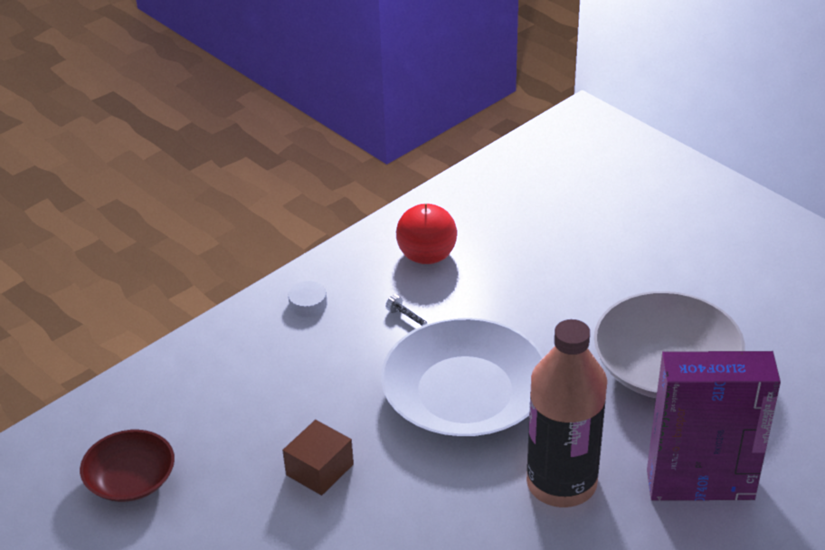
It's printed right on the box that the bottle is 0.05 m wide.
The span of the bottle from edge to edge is 0.05 m.
